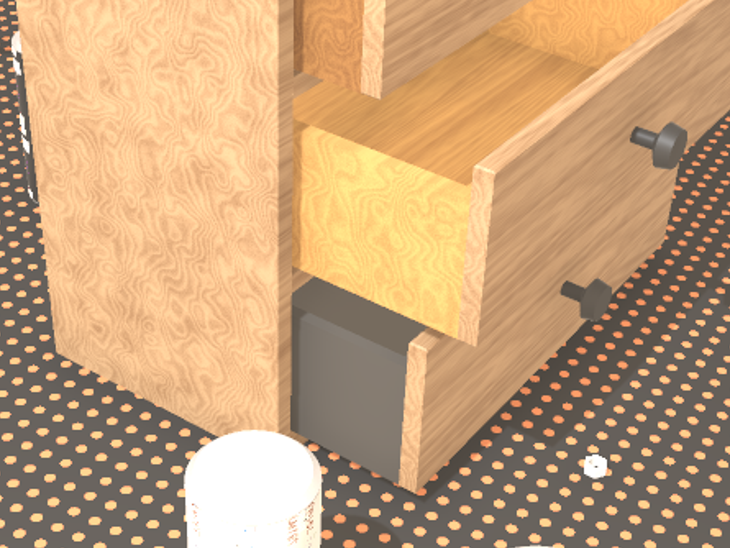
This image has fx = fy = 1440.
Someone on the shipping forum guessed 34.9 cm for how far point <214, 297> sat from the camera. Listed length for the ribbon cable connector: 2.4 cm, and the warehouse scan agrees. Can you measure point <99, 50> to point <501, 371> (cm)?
30.5
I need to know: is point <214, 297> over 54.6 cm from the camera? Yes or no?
yes
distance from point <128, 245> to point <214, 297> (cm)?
6.6
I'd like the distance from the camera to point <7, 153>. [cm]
116.1
